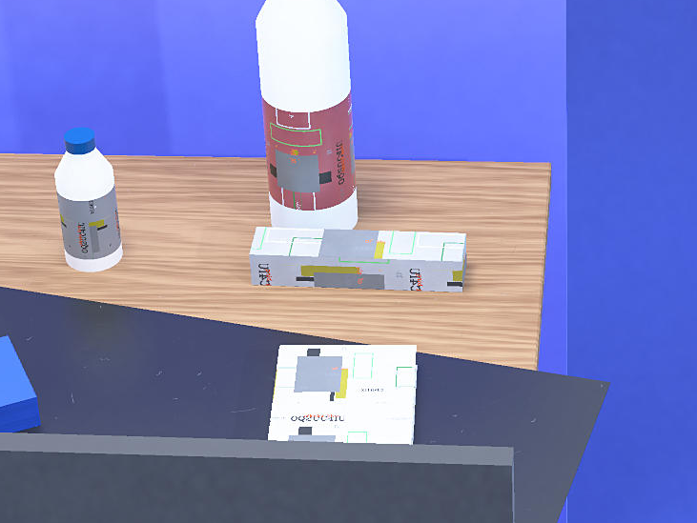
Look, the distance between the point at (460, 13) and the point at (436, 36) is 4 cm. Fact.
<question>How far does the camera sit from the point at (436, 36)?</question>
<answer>293 cm</answer>
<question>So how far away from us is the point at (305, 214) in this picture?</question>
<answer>271 cm</answer>
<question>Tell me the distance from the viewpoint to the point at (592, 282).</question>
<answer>390 cm</answer>
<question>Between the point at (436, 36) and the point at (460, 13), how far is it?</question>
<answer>4 cm</answer>
